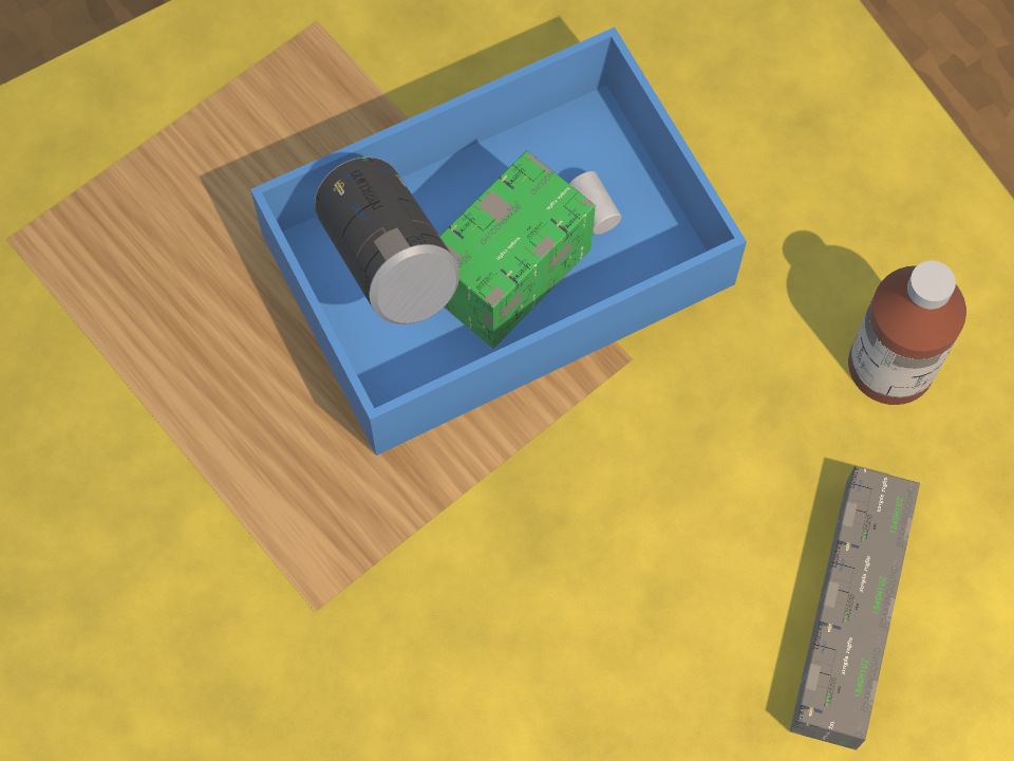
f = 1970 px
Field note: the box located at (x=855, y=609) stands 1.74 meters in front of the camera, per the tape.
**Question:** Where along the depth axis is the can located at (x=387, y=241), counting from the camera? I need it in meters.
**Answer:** 1.72 meters

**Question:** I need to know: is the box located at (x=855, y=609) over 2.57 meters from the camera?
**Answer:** Nope

